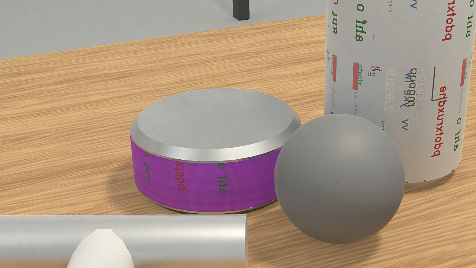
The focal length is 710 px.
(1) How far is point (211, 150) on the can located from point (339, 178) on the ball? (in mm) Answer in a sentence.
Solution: My estimate is 66 mm.
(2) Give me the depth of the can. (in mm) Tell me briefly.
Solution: About 315 mm from the camera.
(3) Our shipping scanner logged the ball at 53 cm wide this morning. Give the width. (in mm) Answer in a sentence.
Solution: I think there's been a mix-up: it looks like 53 mm, not 53 cm.
